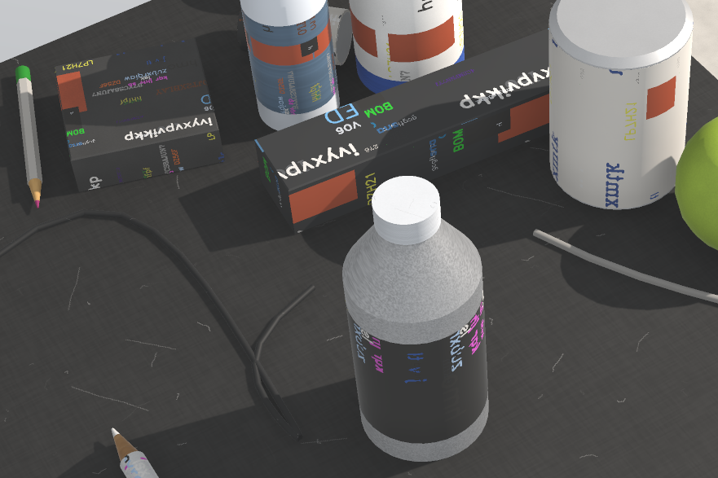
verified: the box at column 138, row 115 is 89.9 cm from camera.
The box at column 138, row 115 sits 89.9 cm from the camera.
